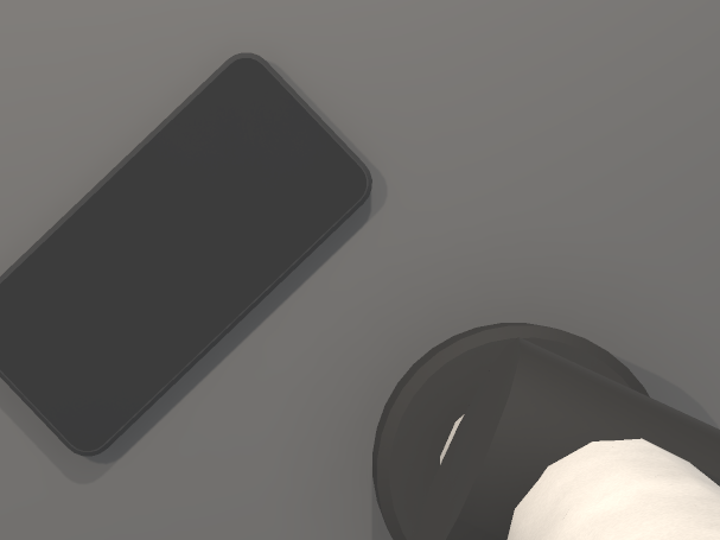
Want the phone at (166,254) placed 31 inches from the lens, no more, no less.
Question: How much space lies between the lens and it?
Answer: 27.3 inches.

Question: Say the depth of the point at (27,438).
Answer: 27.5 inches.

